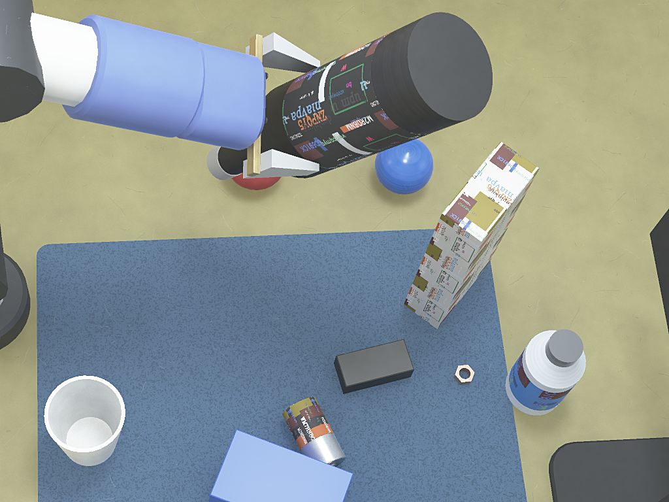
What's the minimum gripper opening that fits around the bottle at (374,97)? About 7.3 centimetres.
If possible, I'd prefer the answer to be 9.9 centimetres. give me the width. About 7.3 centimetres.
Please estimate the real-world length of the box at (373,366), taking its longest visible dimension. About 6.8 centimetres.
